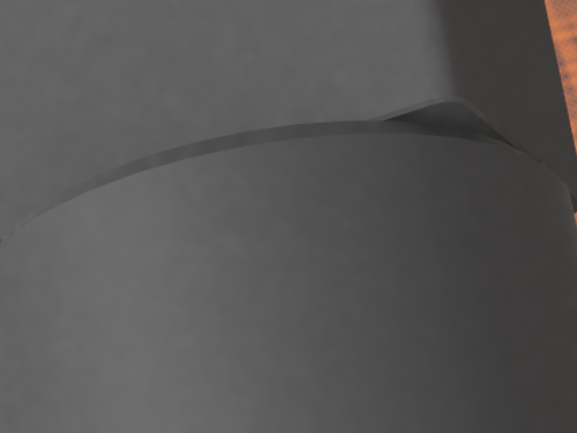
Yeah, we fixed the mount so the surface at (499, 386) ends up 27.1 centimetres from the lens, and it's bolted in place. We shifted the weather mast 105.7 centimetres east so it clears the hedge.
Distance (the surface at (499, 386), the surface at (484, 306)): 0.7 centimetres
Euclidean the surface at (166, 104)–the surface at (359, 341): 3.5 centimetres
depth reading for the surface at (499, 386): 27.1 centimetres
